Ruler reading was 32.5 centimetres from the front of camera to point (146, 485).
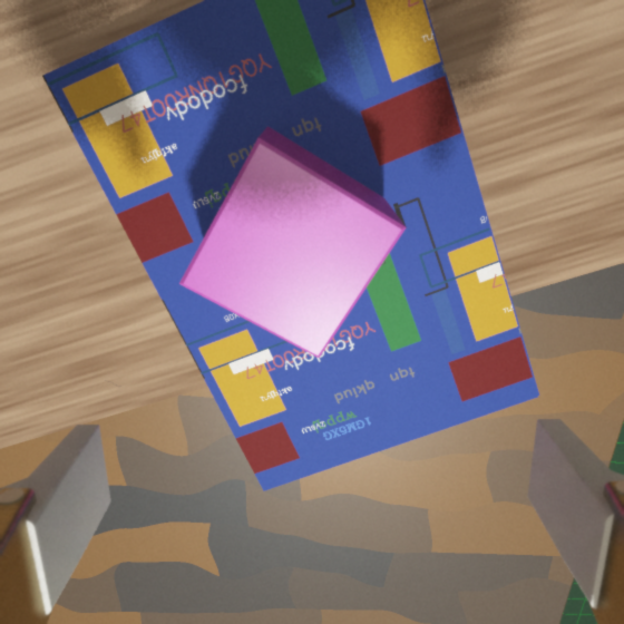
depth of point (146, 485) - 32.5 centimetres.
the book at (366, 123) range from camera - 23.7 centimetres.
